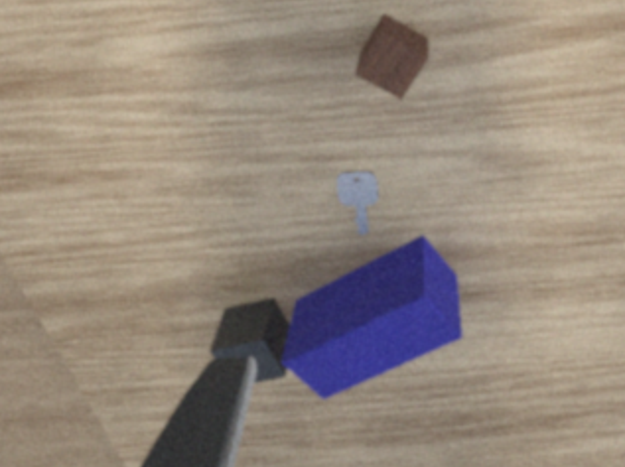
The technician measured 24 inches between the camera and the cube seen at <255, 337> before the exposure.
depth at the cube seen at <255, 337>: 24 inches
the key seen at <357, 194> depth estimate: 21.5 inches
